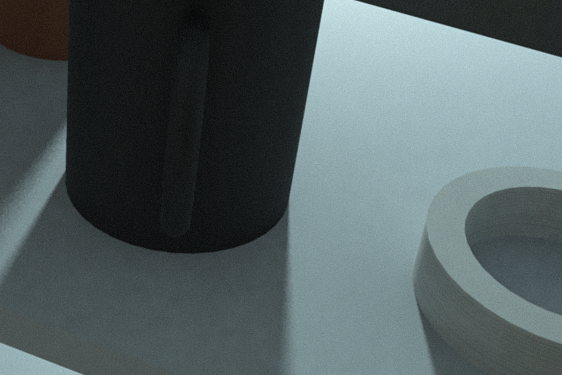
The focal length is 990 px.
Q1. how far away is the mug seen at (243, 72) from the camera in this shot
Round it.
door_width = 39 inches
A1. 13 inches

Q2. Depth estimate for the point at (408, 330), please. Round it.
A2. 13 inches

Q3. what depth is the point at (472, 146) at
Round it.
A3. 18 inches

